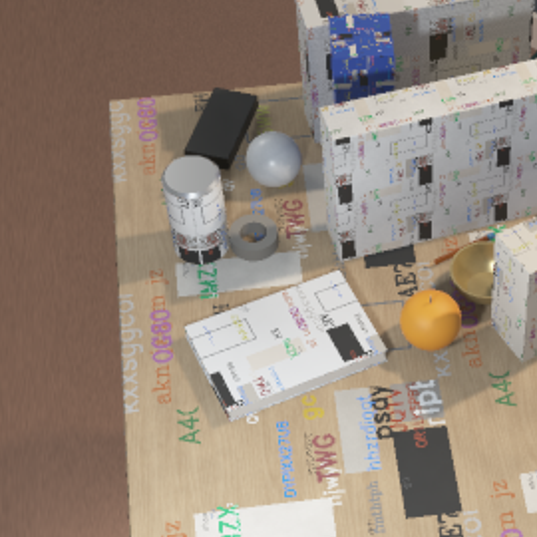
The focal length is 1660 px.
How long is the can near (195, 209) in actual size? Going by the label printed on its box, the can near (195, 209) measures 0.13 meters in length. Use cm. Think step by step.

Actual size = 13.0 cm, as given
No estimate is needed, so the answer is 13.0 cm.
